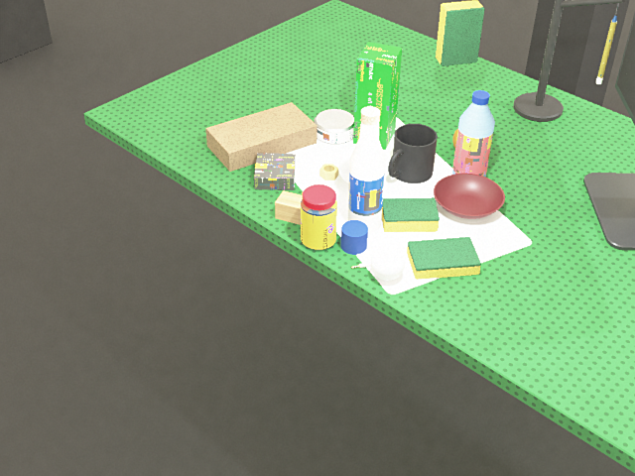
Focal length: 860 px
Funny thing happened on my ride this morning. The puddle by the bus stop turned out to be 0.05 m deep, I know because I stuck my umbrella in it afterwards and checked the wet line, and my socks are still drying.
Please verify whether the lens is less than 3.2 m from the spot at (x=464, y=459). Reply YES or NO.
YES

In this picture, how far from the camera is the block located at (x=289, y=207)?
1.5 m

